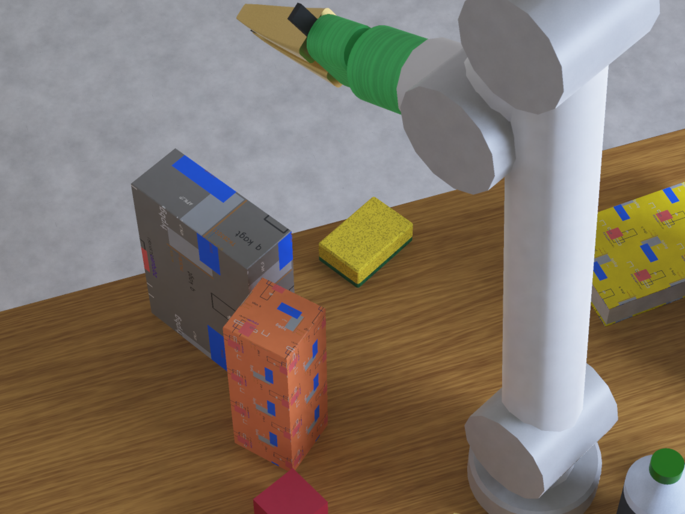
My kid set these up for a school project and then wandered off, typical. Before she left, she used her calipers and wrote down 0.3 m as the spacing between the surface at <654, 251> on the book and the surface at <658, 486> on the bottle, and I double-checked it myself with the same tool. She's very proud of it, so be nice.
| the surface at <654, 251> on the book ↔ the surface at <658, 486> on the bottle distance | 0.3 m |
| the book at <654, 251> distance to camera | 1.6 m |
